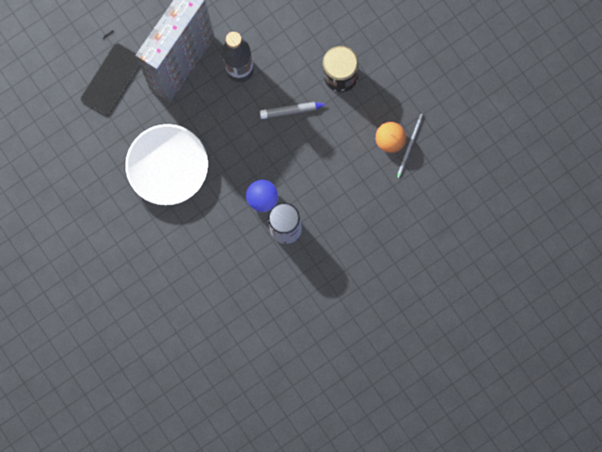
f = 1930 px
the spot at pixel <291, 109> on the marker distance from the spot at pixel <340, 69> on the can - 0.16 m.
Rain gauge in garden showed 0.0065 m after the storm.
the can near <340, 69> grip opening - 0.07 m.
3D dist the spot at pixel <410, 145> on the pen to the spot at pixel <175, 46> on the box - 0.56 m.
